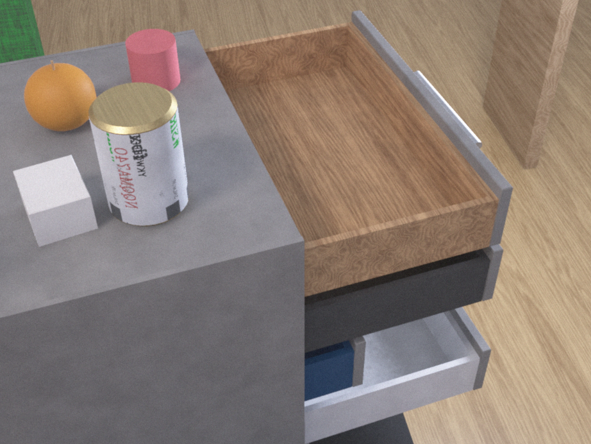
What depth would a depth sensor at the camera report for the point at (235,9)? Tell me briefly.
331.7 cm, roughly.
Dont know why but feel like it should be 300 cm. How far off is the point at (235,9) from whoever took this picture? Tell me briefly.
It's 331.7 cm away.
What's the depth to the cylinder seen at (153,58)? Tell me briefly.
I'd say 85.1 cm.
